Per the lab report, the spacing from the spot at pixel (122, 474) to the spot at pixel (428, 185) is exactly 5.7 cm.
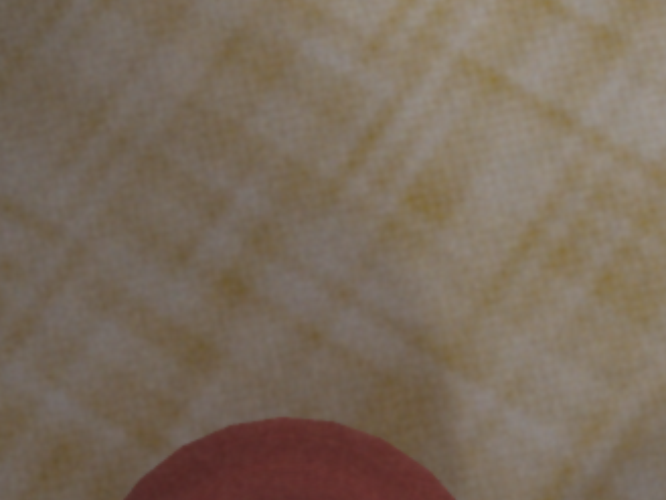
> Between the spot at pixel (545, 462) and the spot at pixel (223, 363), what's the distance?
It comes to 4.4 cm.
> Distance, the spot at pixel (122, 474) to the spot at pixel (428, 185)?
I'll go with the given 5.7 cm.
